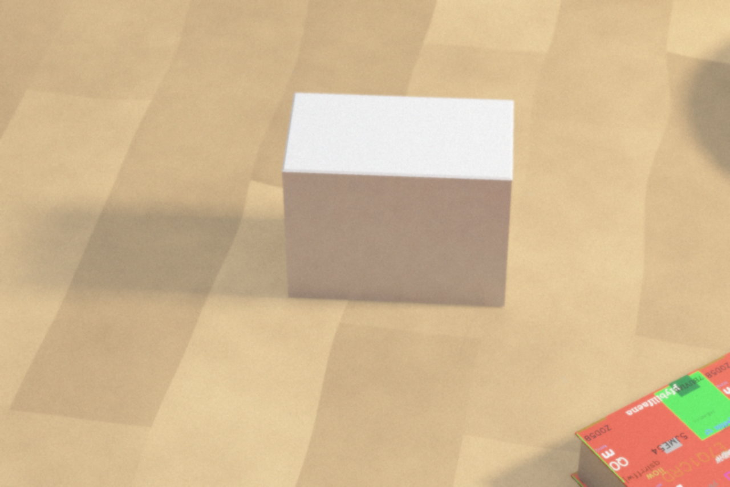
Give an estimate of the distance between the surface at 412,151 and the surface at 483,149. I get 0.027 metres.
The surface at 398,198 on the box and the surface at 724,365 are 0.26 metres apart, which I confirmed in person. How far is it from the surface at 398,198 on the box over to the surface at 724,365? According to the information above, 0.26 metres.
